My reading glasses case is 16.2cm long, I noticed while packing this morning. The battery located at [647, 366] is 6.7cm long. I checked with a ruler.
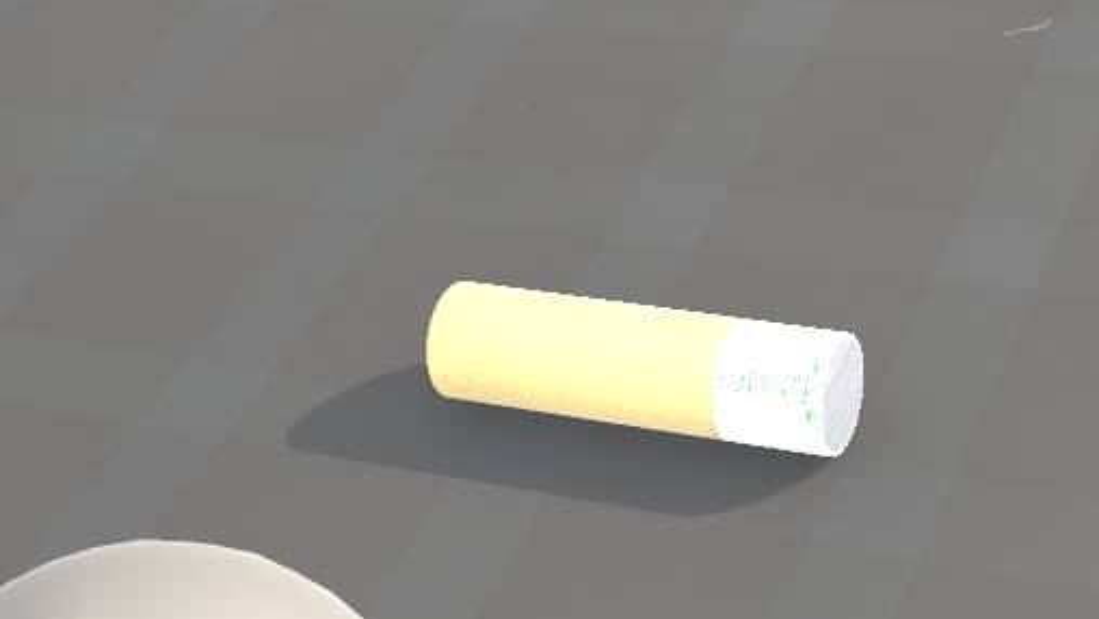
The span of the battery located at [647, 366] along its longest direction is 6.7cm.
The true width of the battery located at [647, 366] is 1.7cm.
